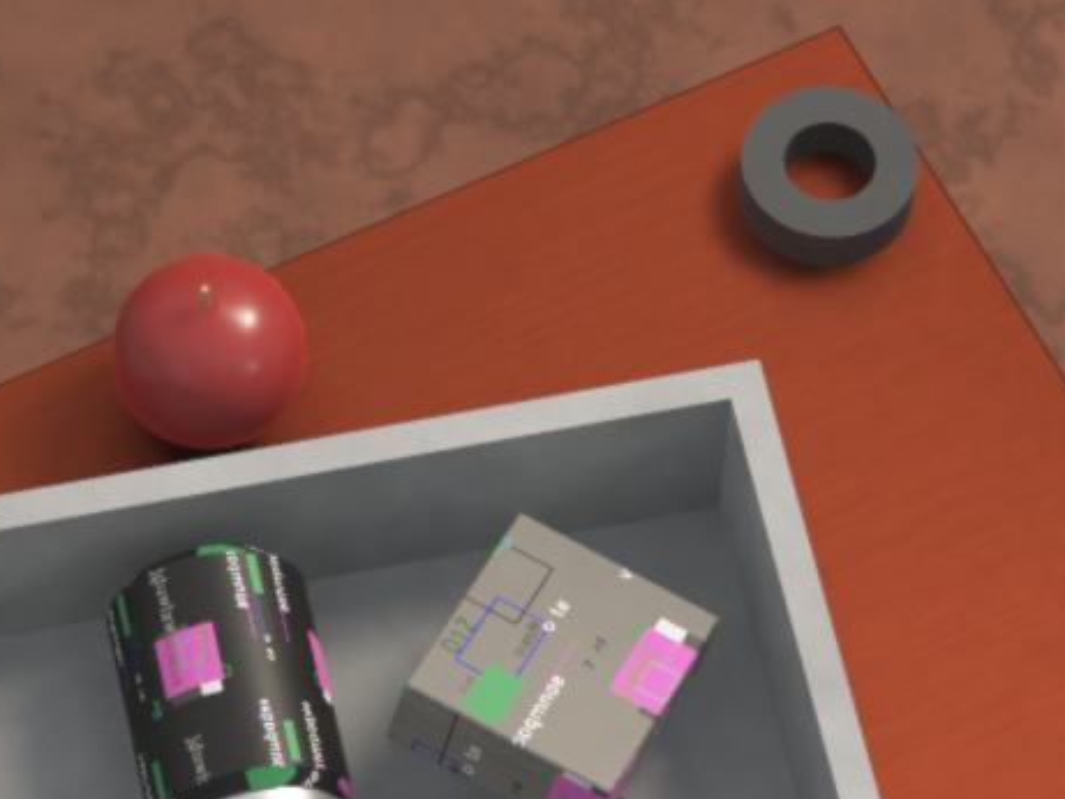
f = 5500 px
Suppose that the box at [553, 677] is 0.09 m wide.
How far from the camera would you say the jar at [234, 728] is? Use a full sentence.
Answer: The camera sees the jar at [234, 728] at a depth of 2.08 m.
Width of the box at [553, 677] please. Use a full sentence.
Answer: In reality, the box at [553, 677] is 0.09 m wide.
